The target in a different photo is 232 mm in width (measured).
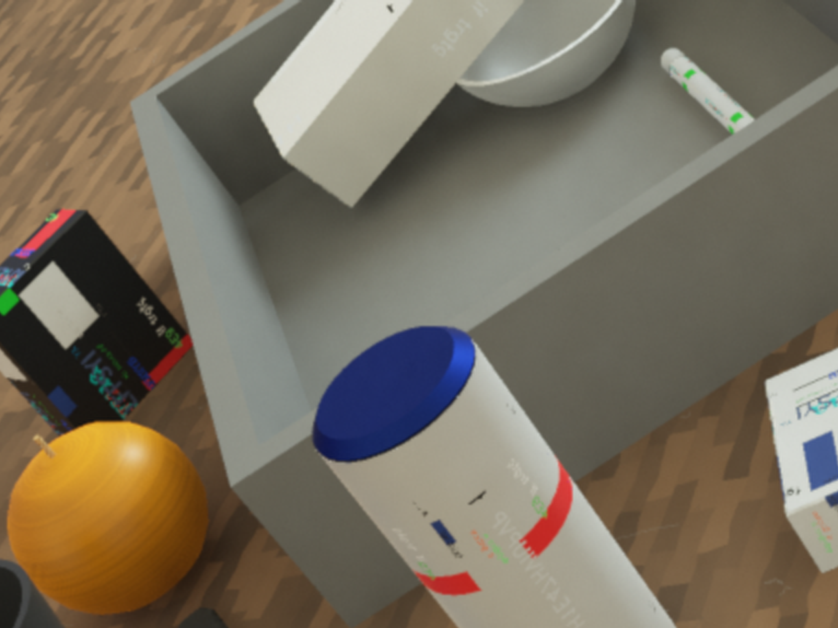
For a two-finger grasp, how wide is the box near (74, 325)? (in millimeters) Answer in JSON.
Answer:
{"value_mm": 88}
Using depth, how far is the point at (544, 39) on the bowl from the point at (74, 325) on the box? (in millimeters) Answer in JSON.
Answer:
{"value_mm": 265}
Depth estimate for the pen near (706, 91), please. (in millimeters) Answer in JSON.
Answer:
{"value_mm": 867}
